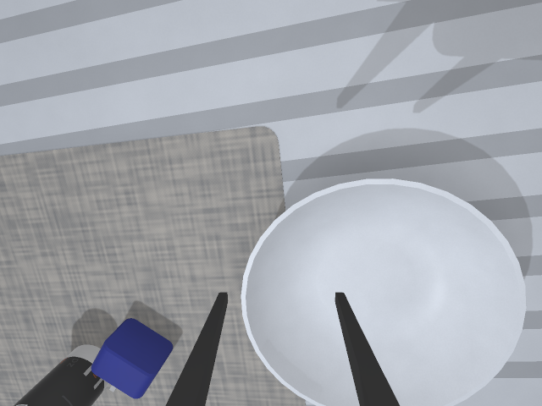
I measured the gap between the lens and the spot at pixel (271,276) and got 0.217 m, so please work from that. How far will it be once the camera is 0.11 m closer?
0.107 m
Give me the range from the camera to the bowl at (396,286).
approximately 0.223 m
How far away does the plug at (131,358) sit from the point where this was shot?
approximately 0.237 m
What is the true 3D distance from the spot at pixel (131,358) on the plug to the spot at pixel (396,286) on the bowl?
approximately 0.208 m
